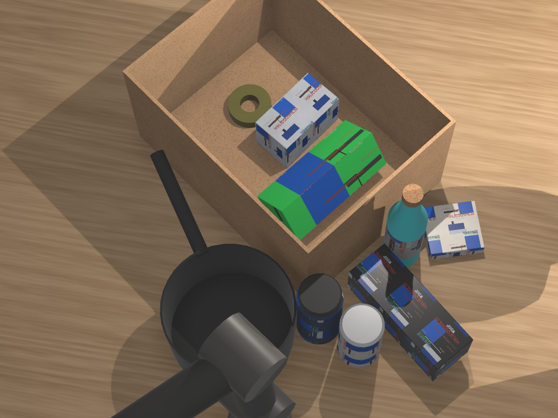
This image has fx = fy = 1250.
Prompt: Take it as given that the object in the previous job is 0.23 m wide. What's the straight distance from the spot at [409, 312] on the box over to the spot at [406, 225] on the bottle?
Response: approx. 0.14 m

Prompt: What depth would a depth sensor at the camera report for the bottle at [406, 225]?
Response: approx. 1.83 m

